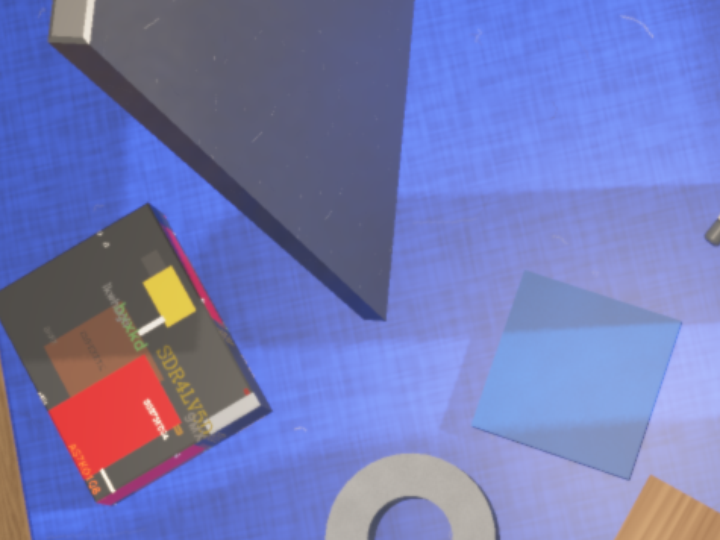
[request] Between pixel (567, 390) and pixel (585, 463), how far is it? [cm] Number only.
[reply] 2.8
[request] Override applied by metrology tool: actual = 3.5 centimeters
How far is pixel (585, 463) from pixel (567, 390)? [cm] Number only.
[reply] 3.5
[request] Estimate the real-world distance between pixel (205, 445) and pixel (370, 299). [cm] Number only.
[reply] 16.4
